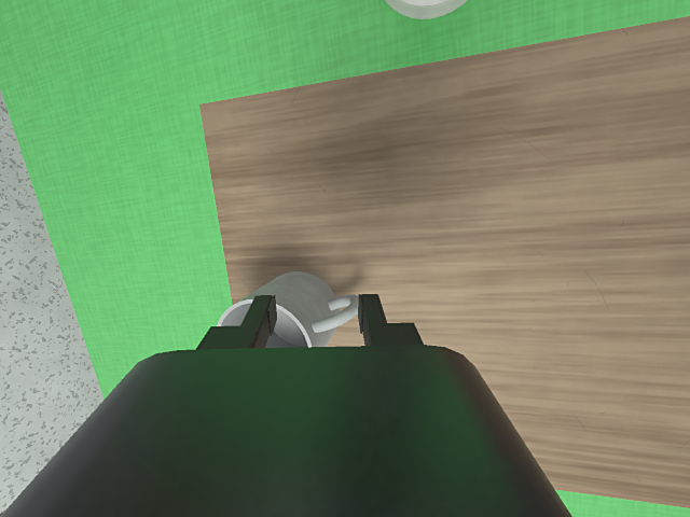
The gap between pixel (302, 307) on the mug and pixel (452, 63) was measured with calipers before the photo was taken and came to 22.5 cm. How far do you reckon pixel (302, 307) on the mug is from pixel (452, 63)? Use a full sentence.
Measured point to point, pixel (302, 307) on the mug and pixel (452, 63) are 22.5 cm apart.
